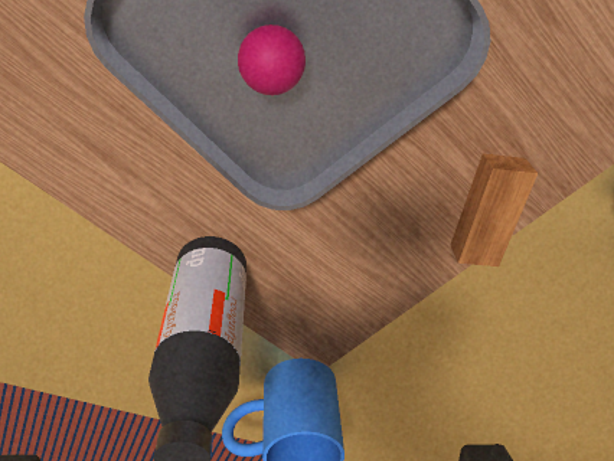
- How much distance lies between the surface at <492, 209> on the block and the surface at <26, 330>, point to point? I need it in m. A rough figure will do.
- 0.38 m
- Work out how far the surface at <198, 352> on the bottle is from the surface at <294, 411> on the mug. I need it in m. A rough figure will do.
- 0.16 m
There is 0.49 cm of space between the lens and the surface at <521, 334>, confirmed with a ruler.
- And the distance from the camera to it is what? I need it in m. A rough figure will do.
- About 0.49 m, going by the photo. Is 0.49 cm a typo?
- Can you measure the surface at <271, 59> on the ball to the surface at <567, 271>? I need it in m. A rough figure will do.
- 0.3 m
